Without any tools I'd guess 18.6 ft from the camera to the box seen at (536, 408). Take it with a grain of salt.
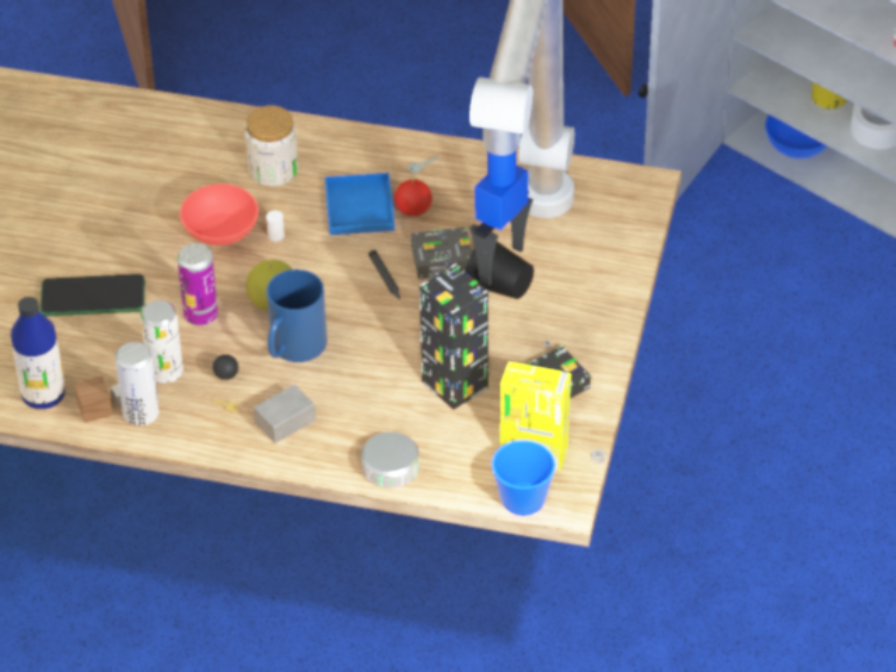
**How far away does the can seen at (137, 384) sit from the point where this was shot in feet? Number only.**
13.7

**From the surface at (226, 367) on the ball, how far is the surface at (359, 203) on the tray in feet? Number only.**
1.4

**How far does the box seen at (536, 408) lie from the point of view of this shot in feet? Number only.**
13.5

